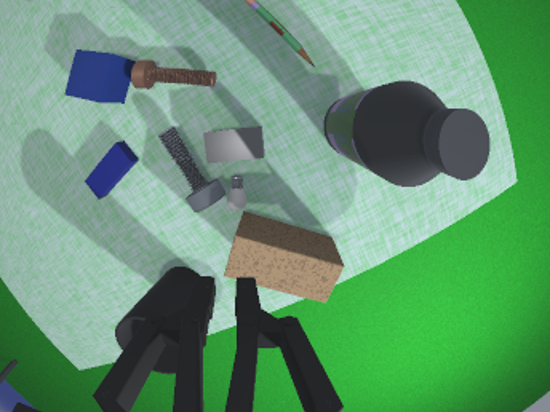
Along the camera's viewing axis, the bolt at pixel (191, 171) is 25 centimeters out.
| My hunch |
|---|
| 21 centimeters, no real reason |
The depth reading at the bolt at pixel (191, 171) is 25 centimeters.
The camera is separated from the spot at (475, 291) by 110 centimeters.
